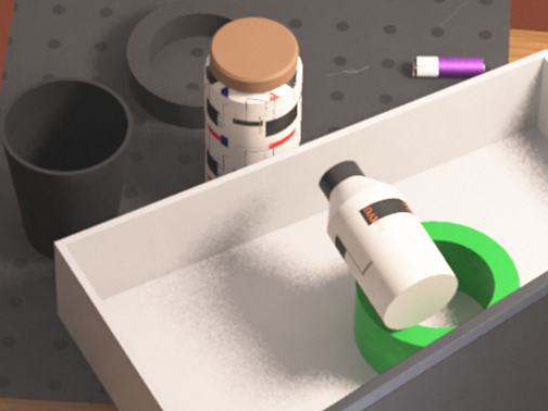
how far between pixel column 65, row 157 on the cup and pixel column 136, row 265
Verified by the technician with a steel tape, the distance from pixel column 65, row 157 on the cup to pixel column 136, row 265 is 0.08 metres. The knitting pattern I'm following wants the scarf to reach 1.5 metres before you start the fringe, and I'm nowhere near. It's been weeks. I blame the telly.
0.08 metres

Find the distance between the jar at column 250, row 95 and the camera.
~1.9 metres

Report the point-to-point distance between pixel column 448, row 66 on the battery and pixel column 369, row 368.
~0.22 metres

